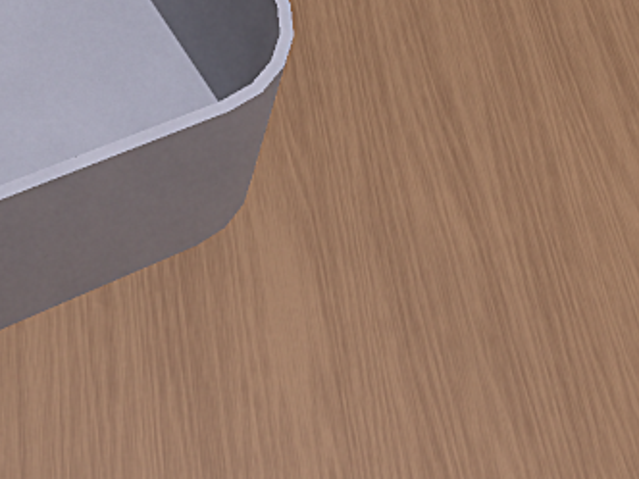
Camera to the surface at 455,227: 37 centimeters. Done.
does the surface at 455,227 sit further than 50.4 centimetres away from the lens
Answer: no
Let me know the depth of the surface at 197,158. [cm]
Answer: ~30.2 centimetres
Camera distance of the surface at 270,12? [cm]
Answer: ~31.7 centimetres
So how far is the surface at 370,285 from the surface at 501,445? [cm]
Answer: ~5.9 centimetres
